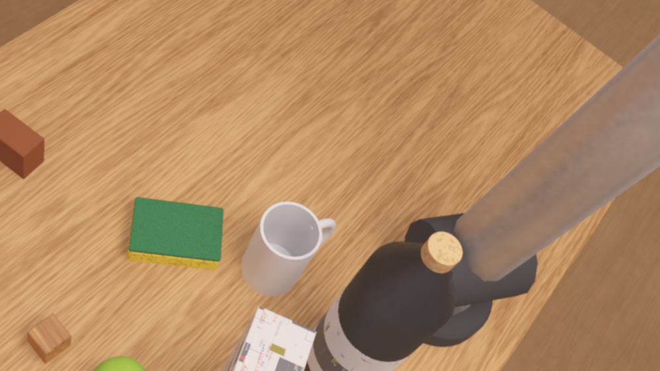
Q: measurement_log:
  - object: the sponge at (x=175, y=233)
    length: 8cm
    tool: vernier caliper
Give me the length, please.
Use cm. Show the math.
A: Actual size = 8.0 cm (your figure)
Answer: 8.0 cm
